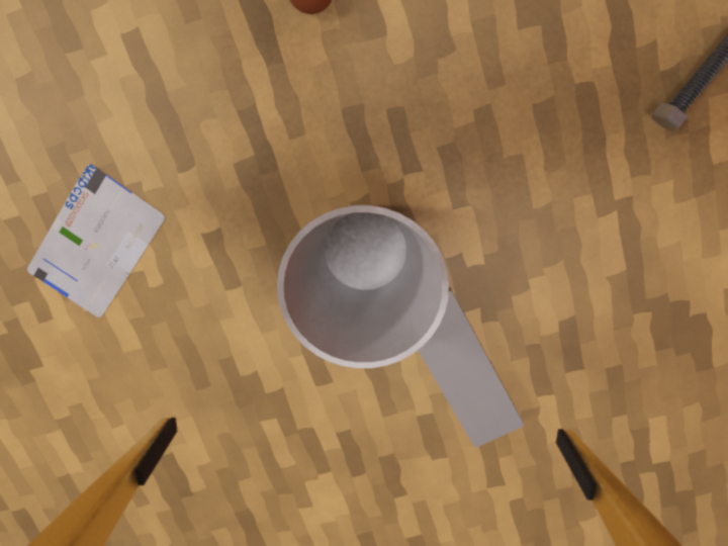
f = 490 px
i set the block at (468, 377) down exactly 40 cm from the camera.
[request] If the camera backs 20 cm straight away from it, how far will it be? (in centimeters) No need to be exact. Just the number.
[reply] 60
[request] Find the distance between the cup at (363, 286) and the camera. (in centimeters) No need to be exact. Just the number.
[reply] 41
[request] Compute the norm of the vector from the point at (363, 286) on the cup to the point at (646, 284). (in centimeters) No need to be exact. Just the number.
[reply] 24
